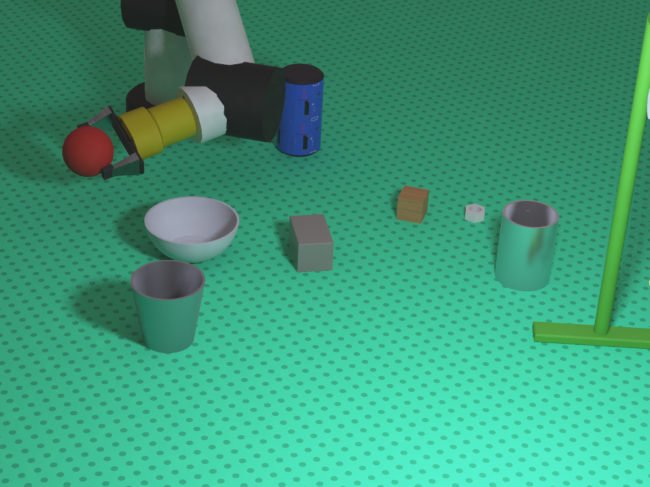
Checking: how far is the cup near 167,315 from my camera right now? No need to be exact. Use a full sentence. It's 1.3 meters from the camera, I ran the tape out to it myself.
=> The distance between the lens and the cup near 167,315 is 1.3 meters.
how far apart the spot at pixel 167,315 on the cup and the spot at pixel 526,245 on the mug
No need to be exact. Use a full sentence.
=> The spot at pixel 167,315 on the cup and the spot at pixel 526,245 on the mug are 0.4 meters apart.
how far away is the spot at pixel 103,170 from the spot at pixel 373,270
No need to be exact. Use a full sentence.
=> As the crow flies, the spot at pixel 373,270 to the spot at pixel 103,170 is 0.3 meters.
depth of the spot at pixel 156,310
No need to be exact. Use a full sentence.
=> The scene depth at the spot at pixel 156,310 is 1.3 meters.
